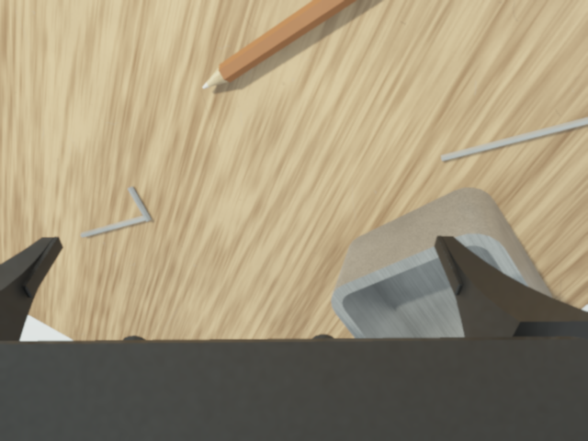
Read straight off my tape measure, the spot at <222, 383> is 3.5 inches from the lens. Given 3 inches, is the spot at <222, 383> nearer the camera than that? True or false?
False.
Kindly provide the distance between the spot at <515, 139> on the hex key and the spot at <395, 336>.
About 7 inches.
